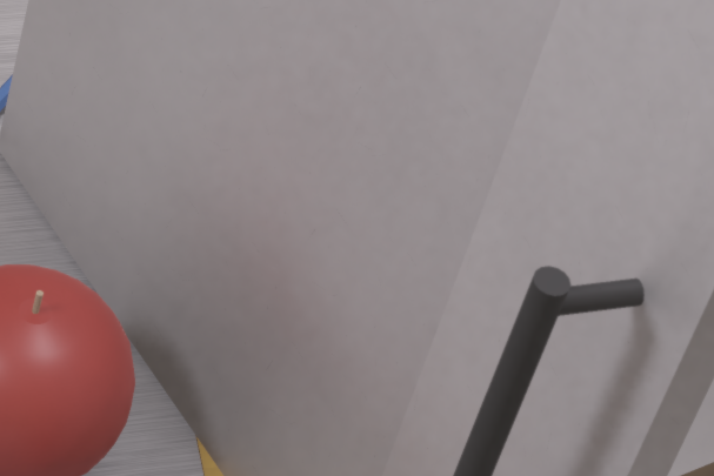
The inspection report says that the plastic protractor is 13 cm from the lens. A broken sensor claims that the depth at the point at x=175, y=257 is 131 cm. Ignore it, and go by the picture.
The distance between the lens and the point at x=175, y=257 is 125 cm.
